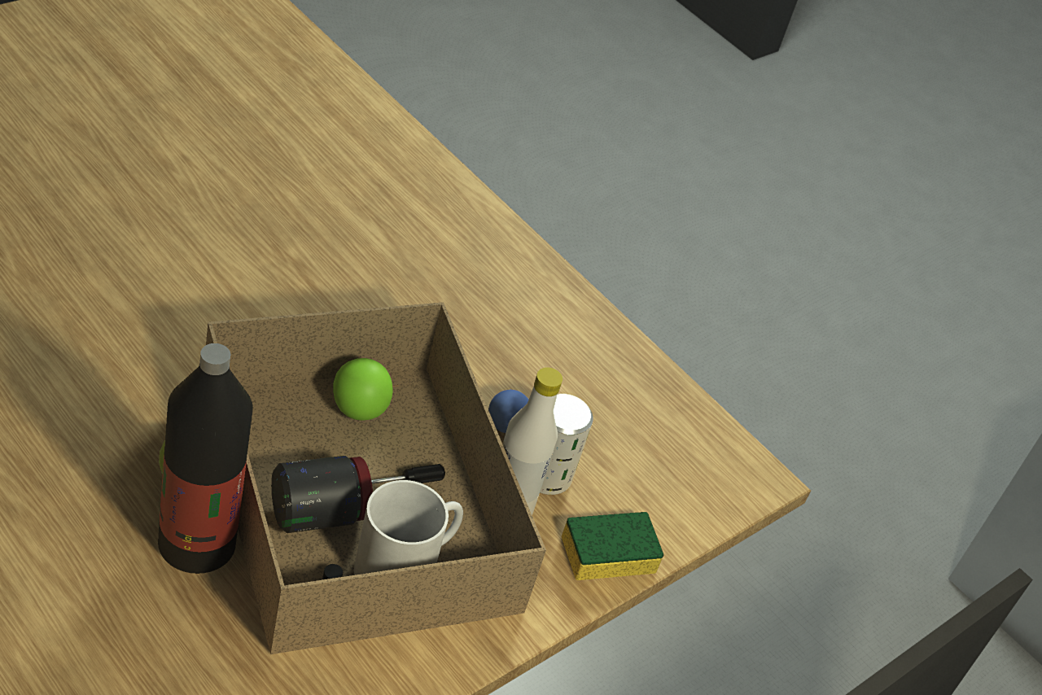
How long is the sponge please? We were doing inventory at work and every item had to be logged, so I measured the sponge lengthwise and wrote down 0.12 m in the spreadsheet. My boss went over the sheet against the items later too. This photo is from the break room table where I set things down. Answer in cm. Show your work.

True span ≈ 12.0 cm, as given
Answer: 12.0 cm
